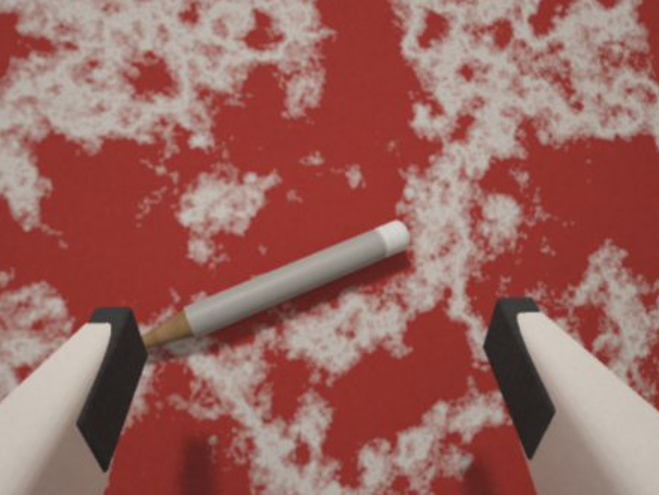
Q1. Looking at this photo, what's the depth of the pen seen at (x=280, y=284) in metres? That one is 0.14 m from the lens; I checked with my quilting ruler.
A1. 0.14 m

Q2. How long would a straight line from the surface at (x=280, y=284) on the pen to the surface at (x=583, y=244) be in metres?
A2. Approximately 0.12 m

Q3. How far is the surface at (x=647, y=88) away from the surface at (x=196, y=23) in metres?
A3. Approximately 0.18 m

